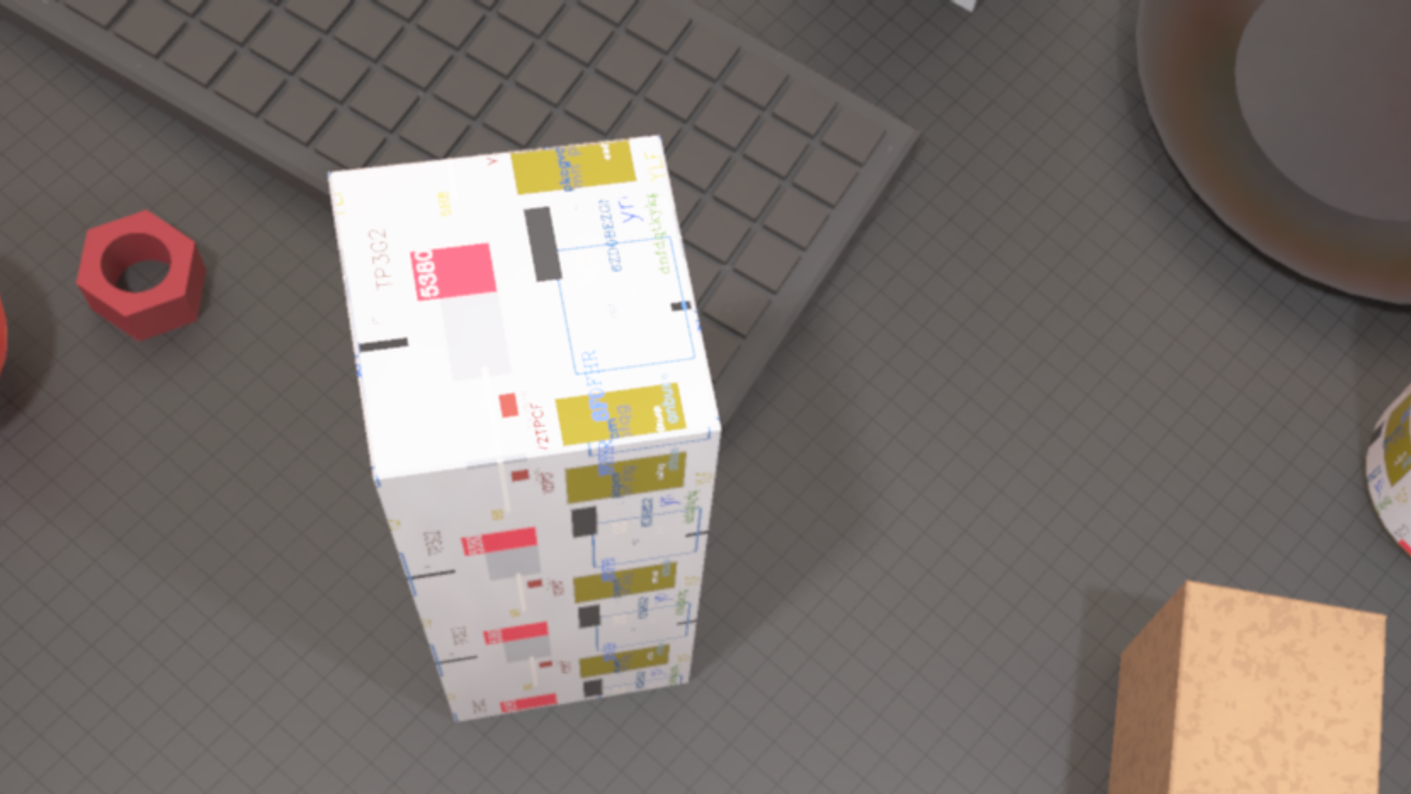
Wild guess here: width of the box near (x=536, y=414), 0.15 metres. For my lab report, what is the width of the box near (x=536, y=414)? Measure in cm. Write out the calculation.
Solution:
Distance ≈ 36.7 cm
Edge pixels: (371, 450), (712, 399)
Span in pixels = √((712 - 371)² + (450 - 399)²) = 345 px
Focal length ≈ 1790 px
Actual span = distance × span in pixels / focal length = 36.7 × 345 / 1790 = 7.1 cm
